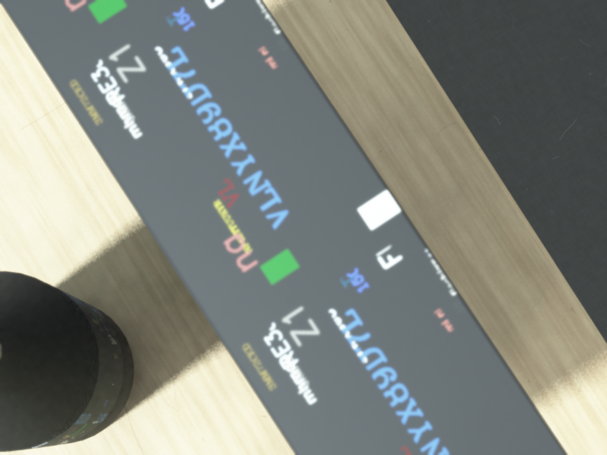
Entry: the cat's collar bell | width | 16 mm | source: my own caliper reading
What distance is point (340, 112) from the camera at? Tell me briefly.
About 674 mm from the camera.
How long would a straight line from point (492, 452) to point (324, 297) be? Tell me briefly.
It comes to 54 mm.
